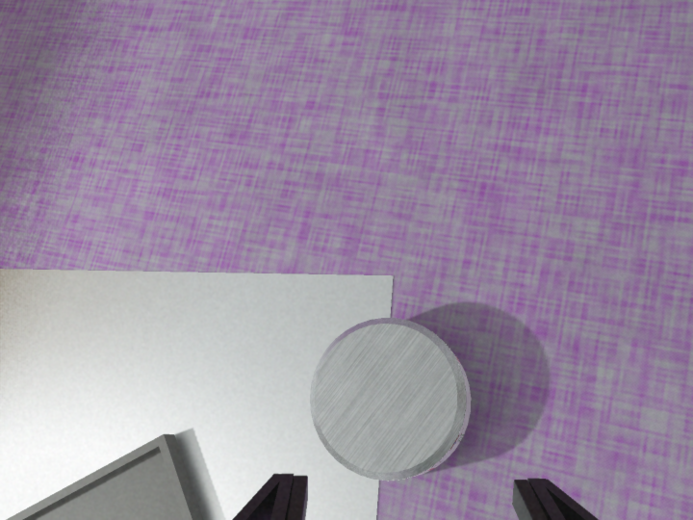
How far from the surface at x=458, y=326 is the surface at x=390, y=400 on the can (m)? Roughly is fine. 0.07 m
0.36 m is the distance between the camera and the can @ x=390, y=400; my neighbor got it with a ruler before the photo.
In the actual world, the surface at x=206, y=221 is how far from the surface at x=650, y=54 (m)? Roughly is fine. 0.32 m
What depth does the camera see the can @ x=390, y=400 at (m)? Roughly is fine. 0.36 m
